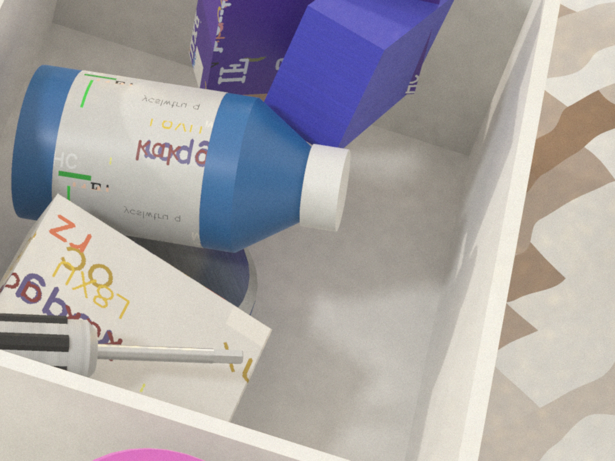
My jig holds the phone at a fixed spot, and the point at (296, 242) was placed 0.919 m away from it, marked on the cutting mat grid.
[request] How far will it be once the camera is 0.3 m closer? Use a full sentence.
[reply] Going by the figure you gave, it's 0.619 m.
